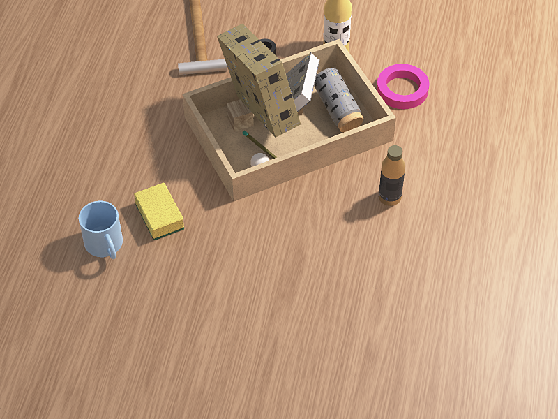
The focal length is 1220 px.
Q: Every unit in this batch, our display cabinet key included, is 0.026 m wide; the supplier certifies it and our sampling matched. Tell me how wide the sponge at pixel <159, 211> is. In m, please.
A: 0.07
